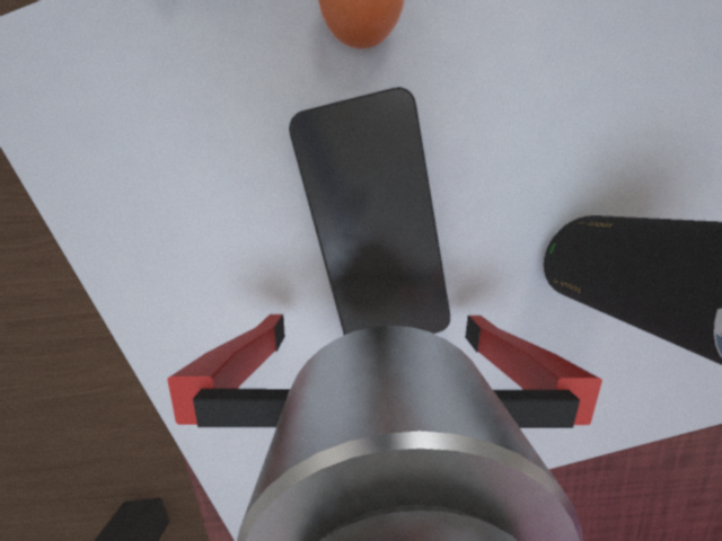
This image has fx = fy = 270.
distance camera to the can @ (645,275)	112 millimetres
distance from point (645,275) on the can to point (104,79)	279 millimetres
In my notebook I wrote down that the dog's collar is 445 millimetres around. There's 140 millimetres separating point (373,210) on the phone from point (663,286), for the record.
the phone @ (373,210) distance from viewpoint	174 millimetres
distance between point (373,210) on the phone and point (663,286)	140 millimetres
